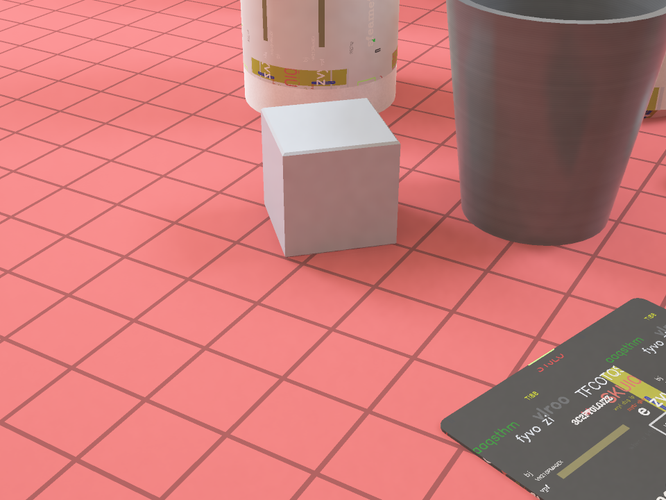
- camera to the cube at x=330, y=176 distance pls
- It's roughly 29.4 centimetres from the lens.
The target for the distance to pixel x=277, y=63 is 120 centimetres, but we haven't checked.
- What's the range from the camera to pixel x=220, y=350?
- 26.4 centimetres or so.
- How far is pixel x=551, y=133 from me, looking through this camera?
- Close to 28.7 centimetres.
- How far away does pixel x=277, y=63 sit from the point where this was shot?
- Depth: 38.6 centimetres.
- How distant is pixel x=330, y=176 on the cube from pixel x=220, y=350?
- Approximately 6.5 centimetres.
